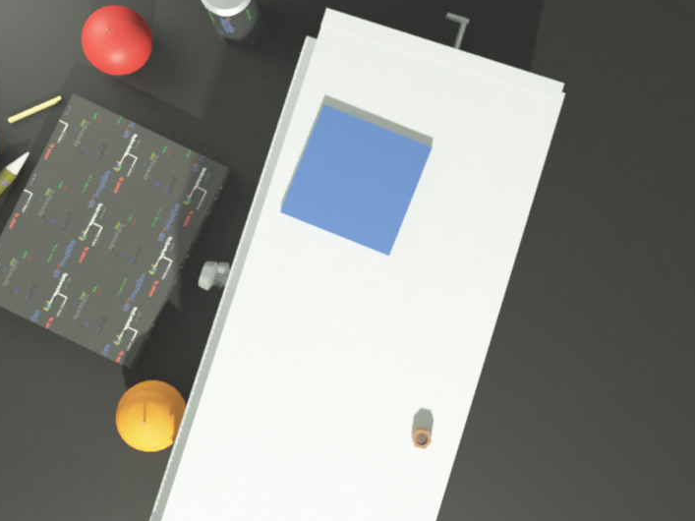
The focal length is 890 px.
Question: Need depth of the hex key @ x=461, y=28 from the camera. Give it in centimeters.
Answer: 99

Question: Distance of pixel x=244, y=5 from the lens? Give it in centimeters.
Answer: 86

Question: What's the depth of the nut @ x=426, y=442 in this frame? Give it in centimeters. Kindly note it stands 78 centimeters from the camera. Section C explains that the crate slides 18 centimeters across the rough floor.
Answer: 78

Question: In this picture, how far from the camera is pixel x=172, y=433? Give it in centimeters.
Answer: 93

